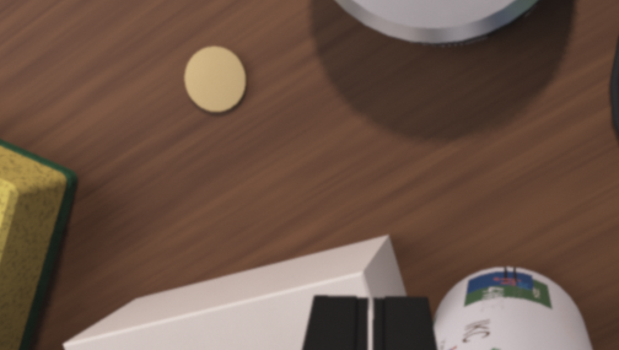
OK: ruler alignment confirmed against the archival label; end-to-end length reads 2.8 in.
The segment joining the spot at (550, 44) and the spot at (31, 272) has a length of 8.1 in.
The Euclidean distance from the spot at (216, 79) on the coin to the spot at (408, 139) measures 2.9 in.
